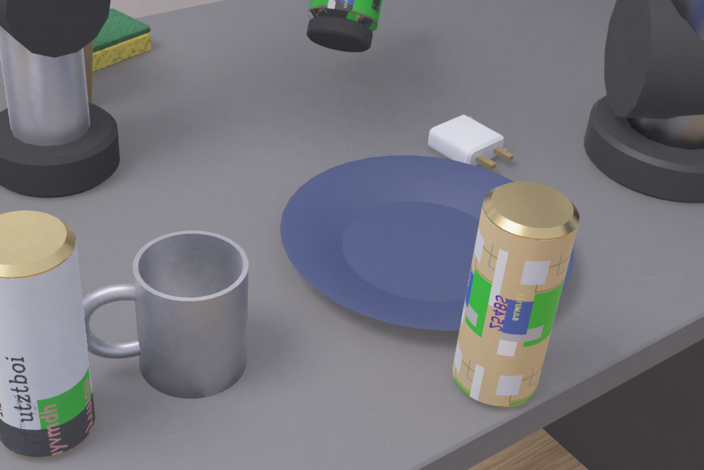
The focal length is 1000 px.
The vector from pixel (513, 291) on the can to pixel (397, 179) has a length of 25 cm.
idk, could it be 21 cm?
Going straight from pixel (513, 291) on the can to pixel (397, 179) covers 25 cm.
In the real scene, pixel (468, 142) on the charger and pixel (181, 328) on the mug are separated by 35 cm, point to point.
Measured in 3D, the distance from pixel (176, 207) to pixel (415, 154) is 21 cm.
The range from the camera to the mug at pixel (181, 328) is 56 cm.
